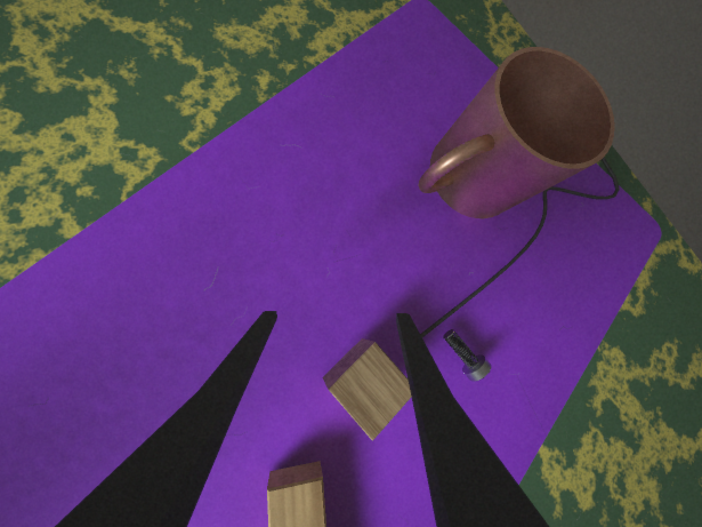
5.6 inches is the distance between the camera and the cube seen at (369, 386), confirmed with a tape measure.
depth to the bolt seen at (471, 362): 6.9 inches
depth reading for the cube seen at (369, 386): 5.6 inches
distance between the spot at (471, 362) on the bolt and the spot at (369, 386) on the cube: 2.9 inches
